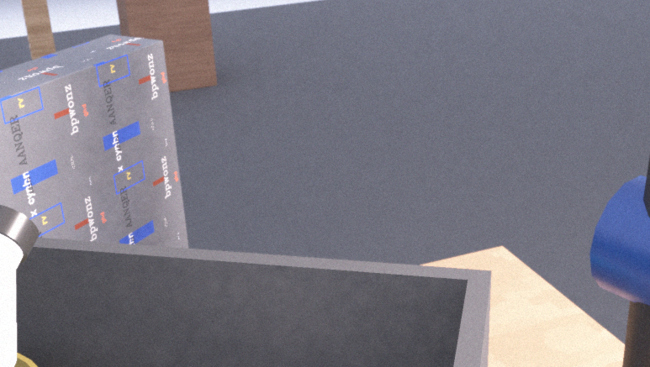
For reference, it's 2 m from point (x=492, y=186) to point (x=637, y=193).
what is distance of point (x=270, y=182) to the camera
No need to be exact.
2.63 m.
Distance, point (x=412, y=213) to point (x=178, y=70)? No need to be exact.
1.5 m.
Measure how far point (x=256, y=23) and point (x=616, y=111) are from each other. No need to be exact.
2.17 m.
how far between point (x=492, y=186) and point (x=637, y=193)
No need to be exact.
2 m.
